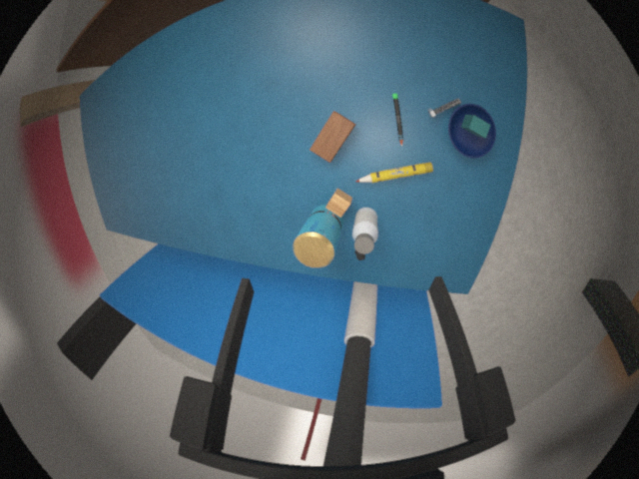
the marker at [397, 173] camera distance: 350 mm
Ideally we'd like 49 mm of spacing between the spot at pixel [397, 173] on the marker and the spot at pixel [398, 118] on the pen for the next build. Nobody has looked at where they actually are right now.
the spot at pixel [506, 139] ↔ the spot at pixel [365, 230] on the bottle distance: 323 mm
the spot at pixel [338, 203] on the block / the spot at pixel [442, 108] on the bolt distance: 247 mm
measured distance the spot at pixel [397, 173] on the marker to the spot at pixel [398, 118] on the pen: 94 mm
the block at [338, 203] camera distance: 386 mm
